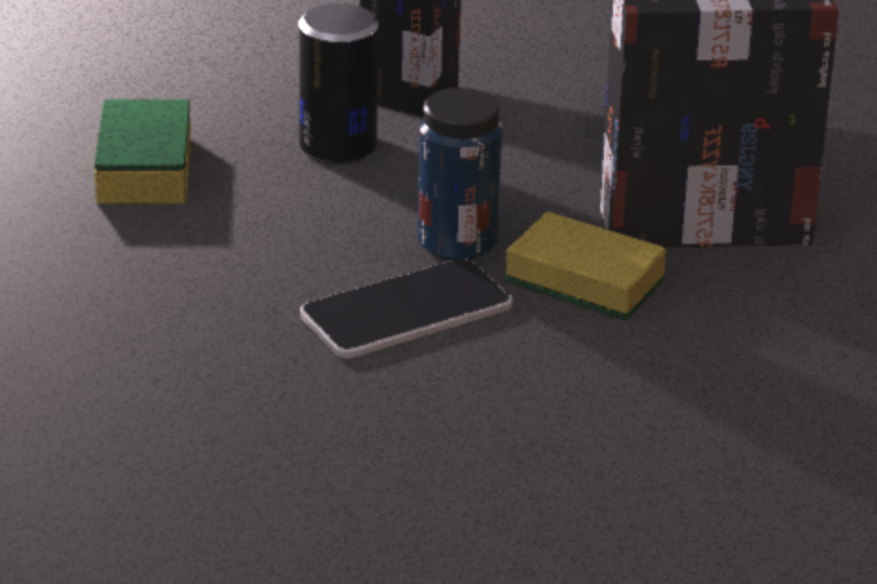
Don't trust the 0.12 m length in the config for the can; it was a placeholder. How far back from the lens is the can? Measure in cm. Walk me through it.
Actual size ≈ 13.2 cm
Opposite edges: (338, 4), (338, 162)
Apparent size = 162 − 4 = 158 px
Focal length ≈ 2450 px
Distance from the camera = focal length × actual size / apparent size = 2450 × 13.2 / 158 = 204.7 cm
